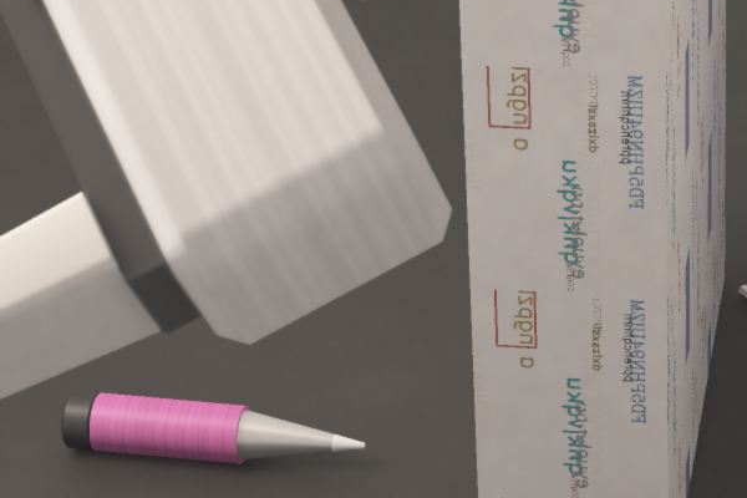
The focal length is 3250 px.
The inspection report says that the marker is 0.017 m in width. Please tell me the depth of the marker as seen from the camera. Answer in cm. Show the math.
True span ≈ 1.7 cm (your figure)
Opposite edges: (210, 459), (215, 403)
Span in pixels = √((215 − 210)² + (459 − 403)²) = 56 px
Distance from the camera = focal length × true span ÷ span in pixels = 3250 × 1.7 ÷ 56 = 98.7 cm
